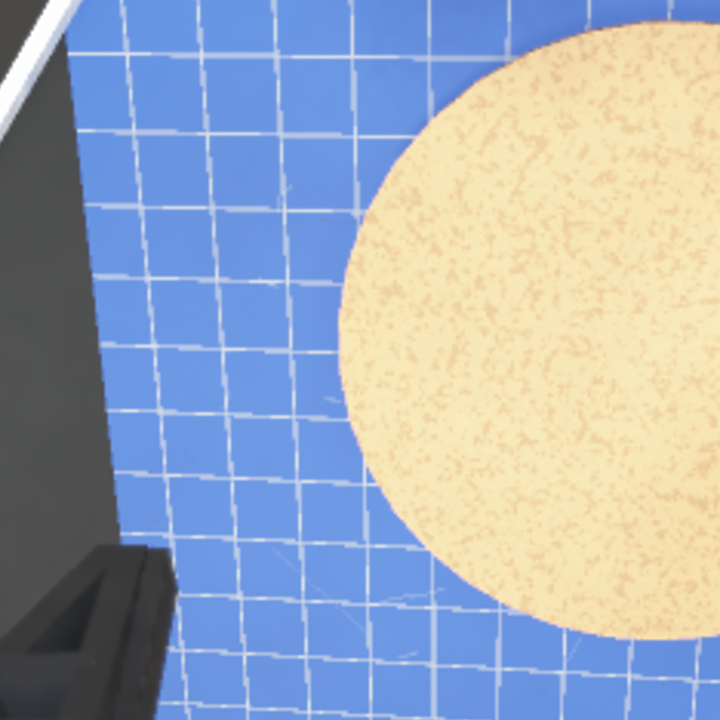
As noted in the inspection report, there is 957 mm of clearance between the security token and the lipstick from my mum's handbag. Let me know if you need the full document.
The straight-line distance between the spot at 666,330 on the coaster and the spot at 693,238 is 15 mm.
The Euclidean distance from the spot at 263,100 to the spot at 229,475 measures 63 mm.
